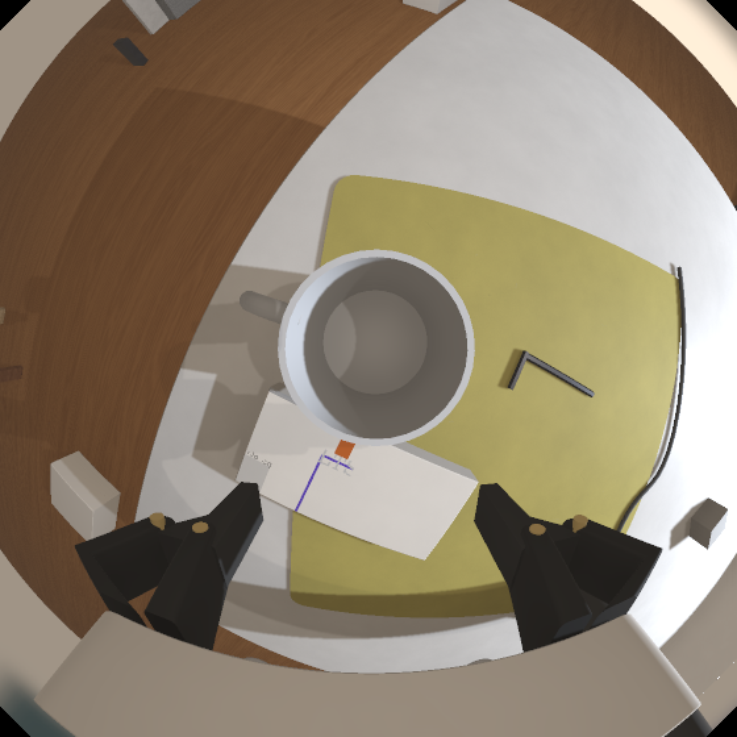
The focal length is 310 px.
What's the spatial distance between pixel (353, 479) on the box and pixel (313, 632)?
~22.5cm.
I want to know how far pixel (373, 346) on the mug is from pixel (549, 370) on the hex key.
~13.5cm.
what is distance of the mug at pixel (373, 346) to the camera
~20.9cm.
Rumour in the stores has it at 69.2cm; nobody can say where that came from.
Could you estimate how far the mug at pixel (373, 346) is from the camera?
~20.9cm.
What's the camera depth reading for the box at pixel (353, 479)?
~20cm.
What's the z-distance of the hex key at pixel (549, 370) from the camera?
~20.8cm.
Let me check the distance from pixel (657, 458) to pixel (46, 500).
~274.5cm.
